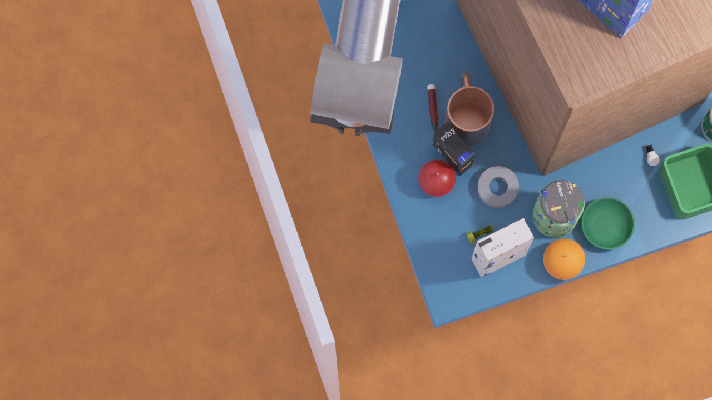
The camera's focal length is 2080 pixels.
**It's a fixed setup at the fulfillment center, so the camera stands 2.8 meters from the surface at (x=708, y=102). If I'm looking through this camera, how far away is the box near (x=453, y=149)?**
2.71 meters

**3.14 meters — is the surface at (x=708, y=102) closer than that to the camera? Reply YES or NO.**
YES

